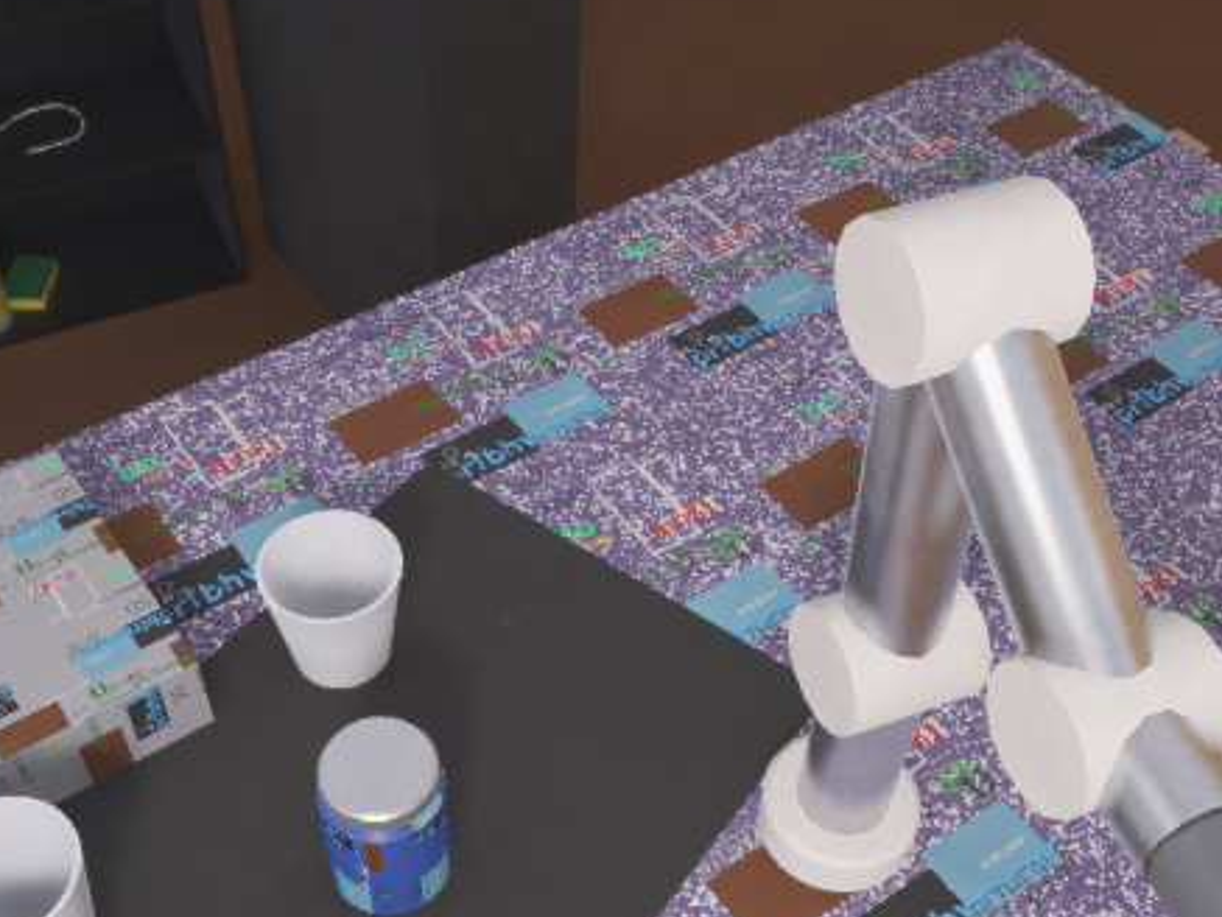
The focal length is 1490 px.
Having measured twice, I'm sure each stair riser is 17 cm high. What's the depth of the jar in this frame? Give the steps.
Physical size ≈ 6.6 cm
Endpoints: (321, 820), (446, 810)
Apparent size = √((446 − 321)² + (820 − 810)²) = 125 px
Distance from the camera = focal length × physical size / apparent size = 1490 × 6.6 / 125 = 78.7 cm
